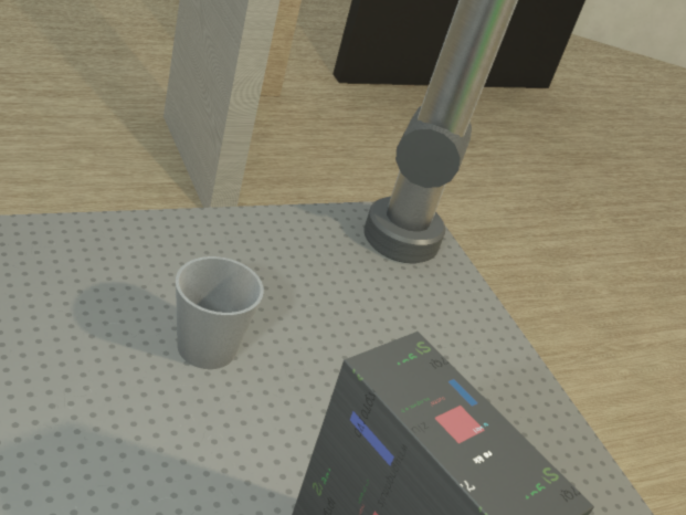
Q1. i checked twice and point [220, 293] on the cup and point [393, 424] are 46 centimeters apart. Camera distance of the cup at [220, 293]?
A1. Approx. 117 centimeters.

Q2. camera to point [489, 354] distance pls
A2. Approx. 129.6 centimeters.

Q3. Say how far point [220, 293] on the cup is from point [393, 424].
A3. 46 centimeters.

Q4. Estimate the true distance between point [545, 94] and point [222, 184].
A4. Approx. 217 centimeters.

